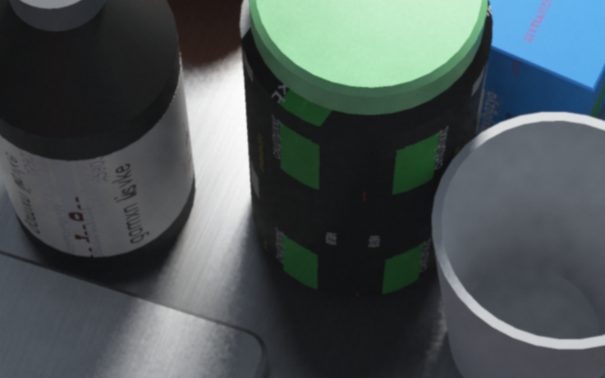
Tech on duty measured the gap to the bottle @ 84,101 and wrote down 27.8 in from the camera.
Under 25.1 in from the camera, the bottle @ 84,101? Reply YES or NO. NO.
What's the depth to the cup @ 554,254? 32.2 in.
